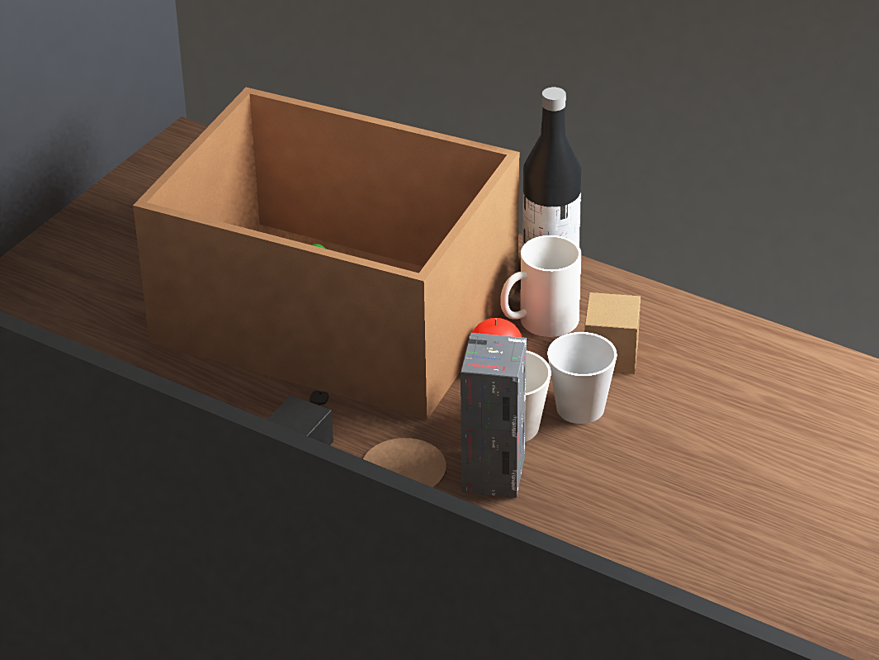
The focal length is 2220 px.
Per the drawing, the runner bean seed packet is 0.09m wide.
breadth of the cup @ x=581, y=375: 0.07m
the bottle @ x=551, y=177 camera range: 2.87m
